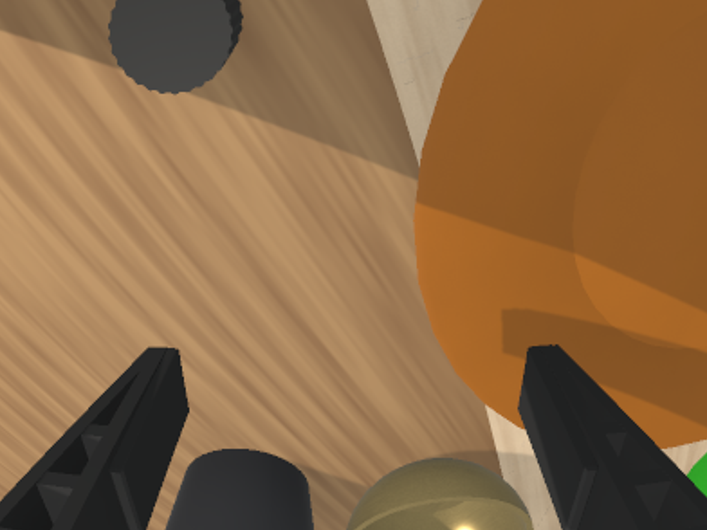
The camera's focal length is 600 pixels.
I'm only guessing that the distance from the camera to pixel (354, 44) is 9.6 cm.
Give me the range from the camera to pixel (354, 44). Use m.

0.162

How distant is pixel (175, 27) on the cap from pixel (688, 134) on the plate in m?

0.16

